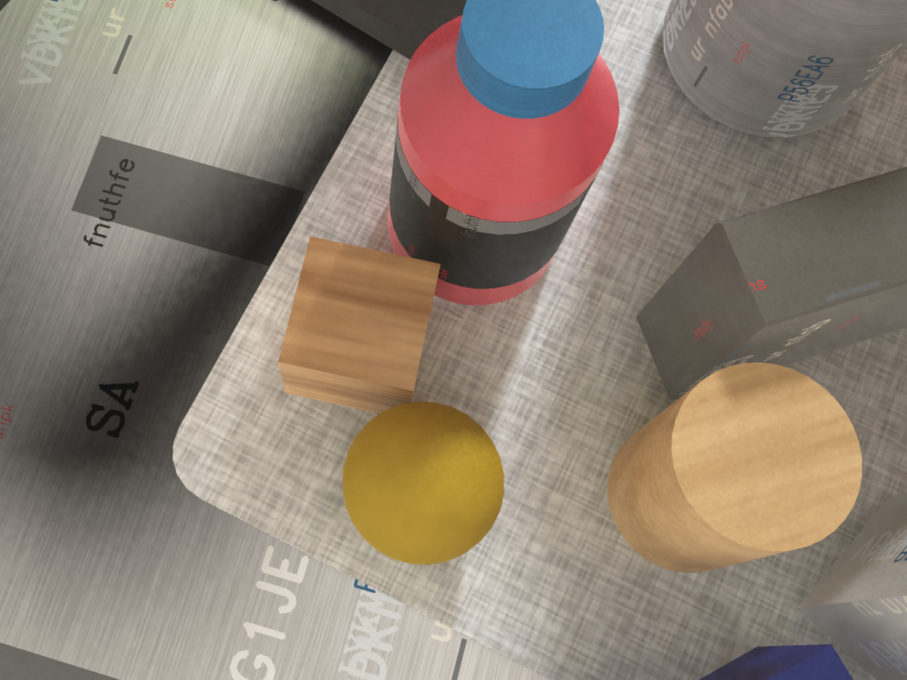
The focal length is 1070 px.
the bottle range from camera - 238 mm
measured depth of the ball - 261 mm
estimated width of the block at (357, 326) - 36 mm
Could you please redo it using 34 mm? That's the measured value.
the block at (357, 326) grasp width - 34 mm
